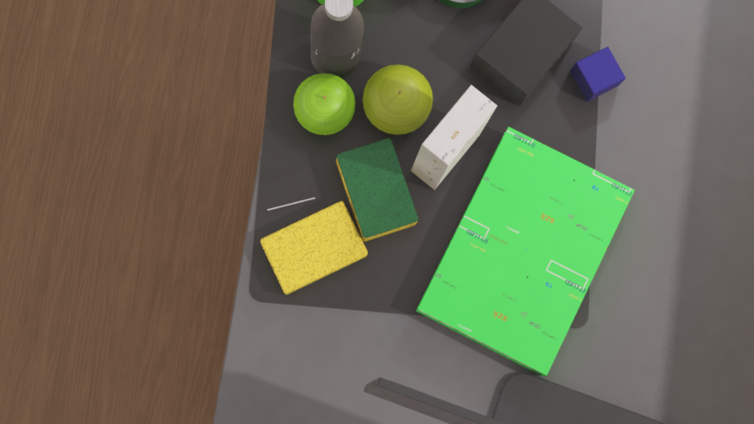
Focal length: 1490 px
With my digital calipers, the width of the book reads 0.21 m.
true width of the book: 0.21 m
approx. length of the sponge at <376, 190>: 0.13 m
